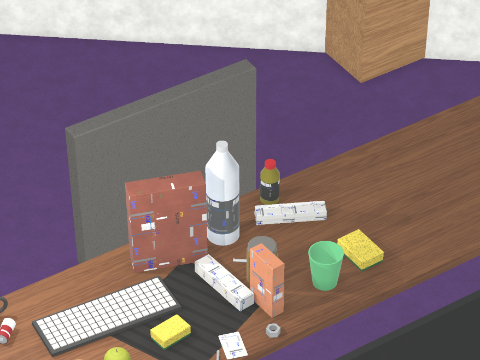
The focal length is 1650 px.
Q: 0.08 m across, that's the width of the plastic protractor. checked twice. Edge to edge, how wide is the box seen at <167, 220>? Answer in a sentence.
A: I'd estimate 0.2 m.
